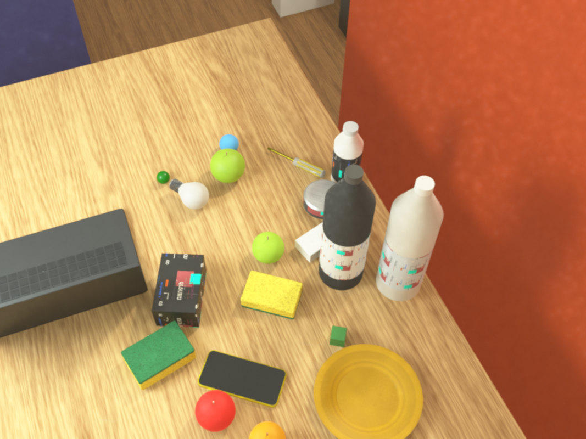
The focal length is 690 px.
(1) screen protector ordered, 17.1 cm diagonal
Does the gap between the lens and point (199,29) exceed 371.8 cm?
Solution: no
